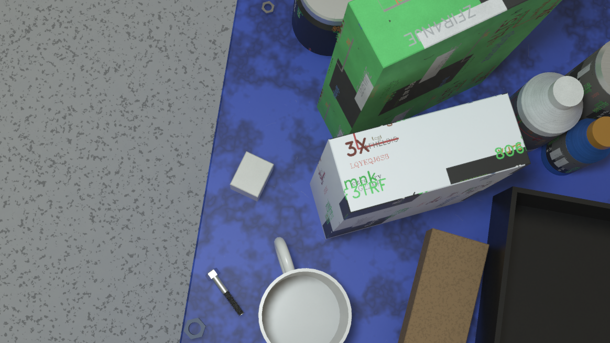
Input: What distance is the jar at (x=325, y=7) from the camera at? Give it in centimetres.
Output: 75 centimeters.
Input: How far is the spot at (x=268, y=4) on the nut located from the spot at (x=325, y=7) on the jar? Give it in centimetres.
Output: 11.7 centimeters.
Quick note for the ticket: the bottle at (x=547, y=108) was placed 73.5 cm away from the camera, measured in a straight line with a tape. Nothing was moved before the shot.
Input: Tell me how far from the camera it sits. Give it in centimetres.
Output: 73.5 centimeters.
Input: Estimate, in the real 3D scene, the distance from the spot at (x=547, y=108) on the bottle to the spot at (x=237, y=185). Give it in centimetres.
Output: 31.5 centimeters.
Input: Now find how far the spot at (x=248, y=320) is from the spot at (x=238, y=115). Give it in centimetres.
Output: 21.7 centimeters.
